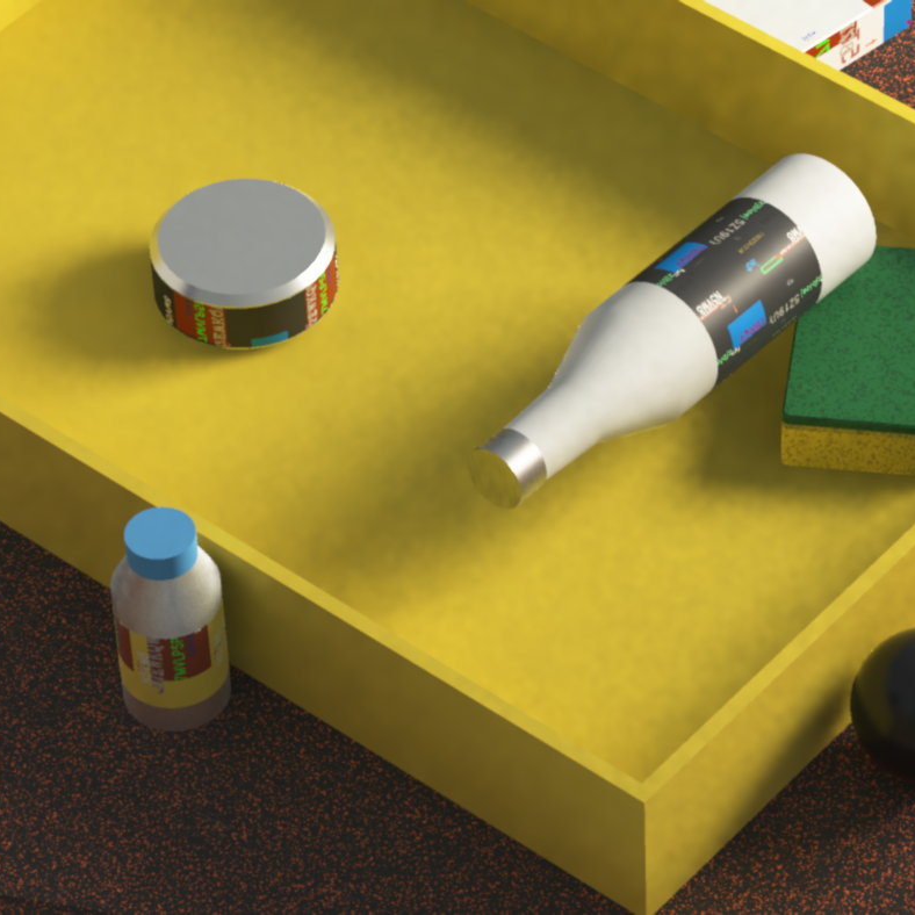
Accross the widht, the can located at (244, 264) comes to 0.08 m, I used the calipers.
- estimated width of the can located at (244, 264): 0.08 m
